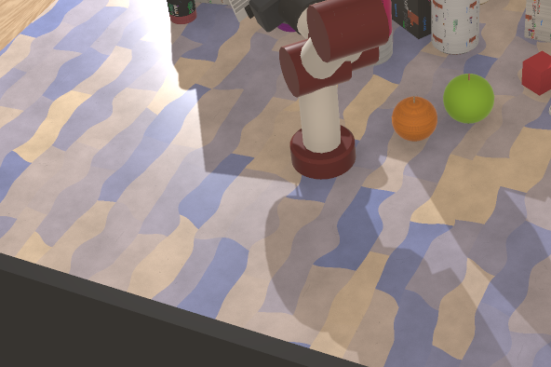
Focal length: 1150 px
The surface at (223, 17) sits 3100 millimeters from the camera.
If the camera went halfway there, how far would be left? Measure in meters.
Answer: 1.55 m.
